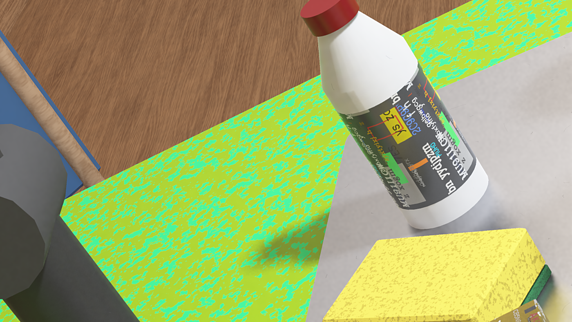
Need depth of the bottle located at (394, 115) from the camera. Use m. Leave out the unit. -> 0.89
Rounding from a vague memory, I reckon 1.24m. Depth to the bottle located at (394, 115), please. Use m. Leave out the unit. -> 0.89
